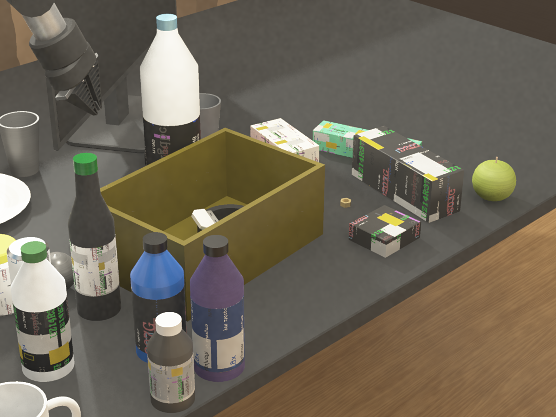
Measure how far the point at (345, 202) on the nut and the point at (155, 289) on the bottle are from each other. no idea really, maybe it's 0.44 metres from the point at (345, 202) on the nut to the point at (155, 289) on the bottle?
approx. 0.5 metres
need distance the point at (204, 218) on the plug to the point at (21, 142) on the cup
approx. 0.37 metres
